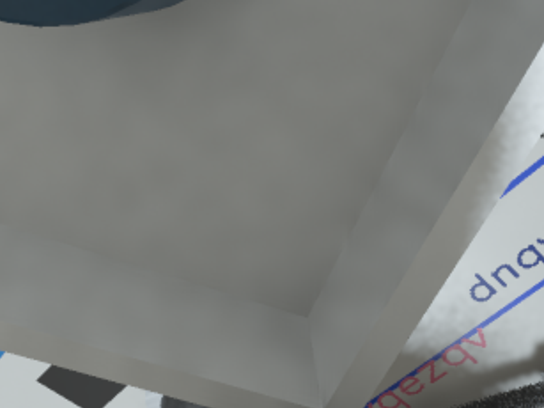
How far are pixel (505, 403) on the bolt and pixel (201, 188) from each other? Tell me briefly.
About 8.7 cm apart.
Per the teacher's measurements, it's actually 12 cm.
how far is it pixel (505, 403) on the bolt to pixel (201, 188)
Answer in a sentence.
The stated value is 12 cm.
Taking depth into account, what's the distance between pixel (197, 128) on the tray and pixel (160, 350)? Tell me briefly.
Straight line: 5.4 cm.
